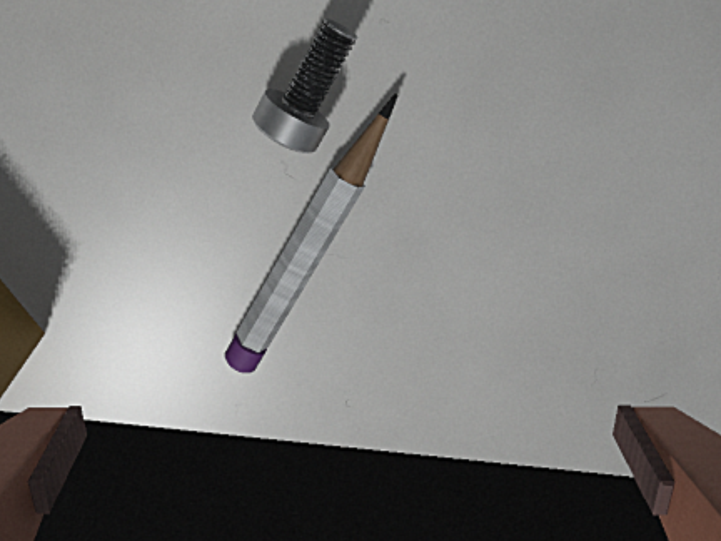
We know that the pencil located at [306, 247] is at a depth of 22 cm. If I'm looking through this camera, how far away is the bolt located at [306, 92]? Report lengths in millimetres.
194mm
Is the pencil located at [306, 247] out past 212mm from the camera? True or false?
true
